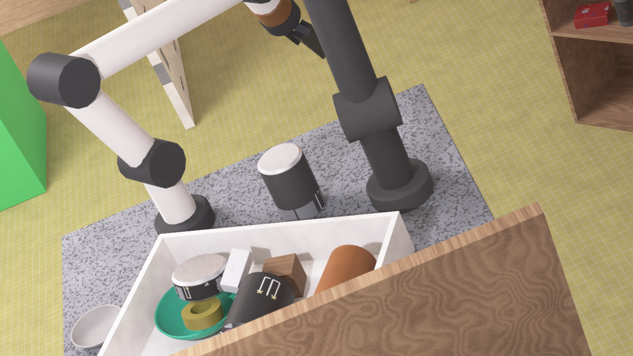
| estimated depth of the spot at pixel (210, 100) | 4.2 m |
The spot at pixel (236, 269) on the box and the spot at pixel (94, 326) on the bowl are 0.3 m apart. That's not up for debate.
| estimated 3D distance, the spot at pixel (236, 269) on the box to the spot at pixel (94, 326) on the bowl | 0.3 m |
